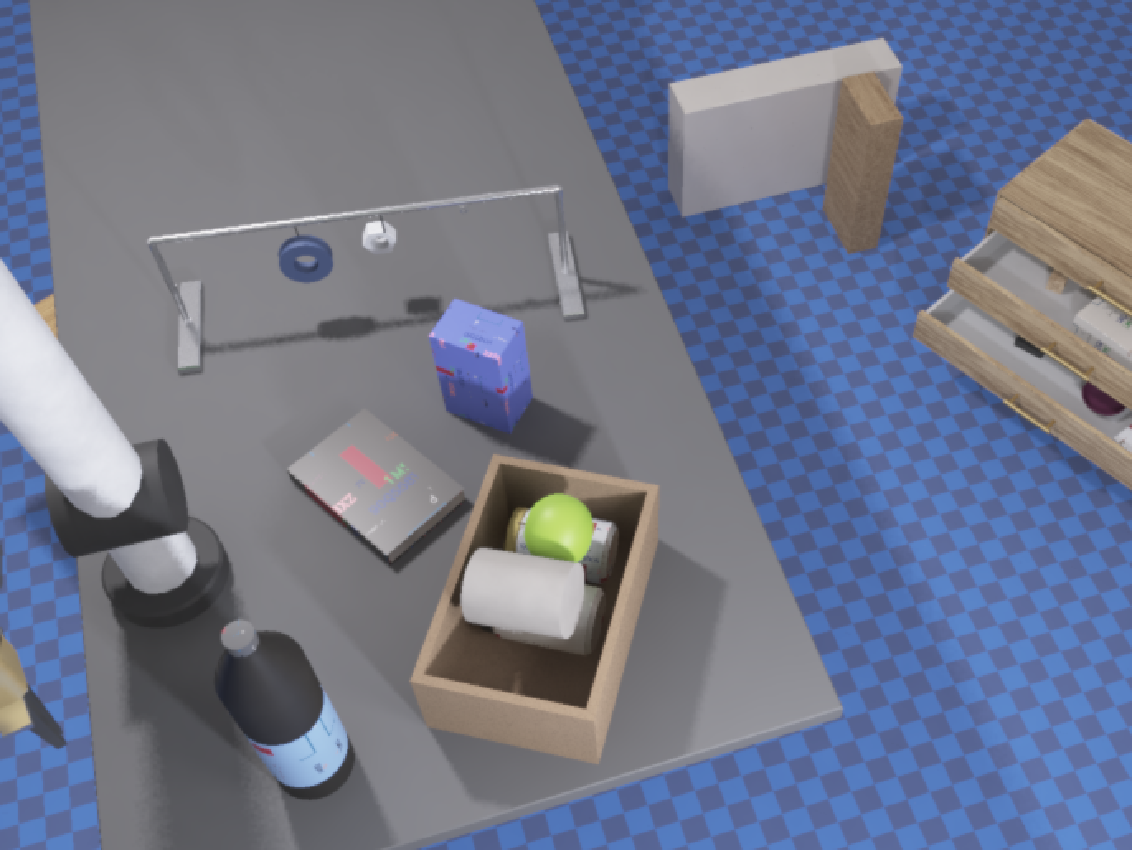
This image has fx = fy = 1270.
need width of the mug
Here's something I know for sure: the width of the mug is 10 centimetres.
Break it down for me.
Actual size ≈ 10.0 cm (given)
Answer: 10.0 cm
